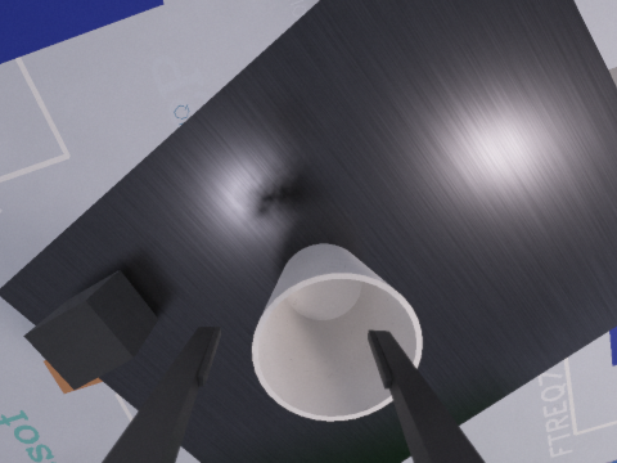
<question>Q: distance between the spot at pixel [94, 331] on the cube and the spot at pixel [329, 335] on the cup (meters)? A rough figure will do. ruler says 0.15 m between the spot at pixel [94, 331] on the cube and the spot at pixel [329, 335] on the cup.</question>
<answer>0.15 m</answer>
